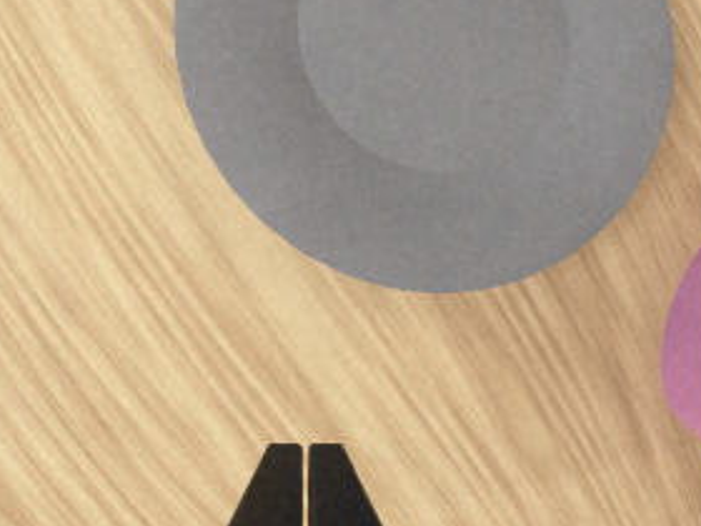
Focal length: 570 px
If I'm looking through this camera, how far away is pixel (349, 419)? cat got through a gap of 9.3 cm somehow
~17.2 cm
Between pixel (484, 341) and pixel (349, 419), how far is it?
~4.7 cm
